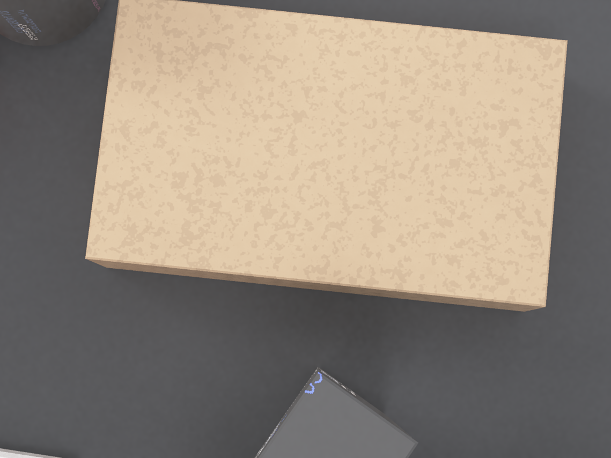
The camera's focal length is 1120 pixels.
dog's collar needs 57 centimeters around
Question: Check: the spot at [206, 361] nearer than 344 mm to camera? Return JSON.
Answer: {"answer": false}

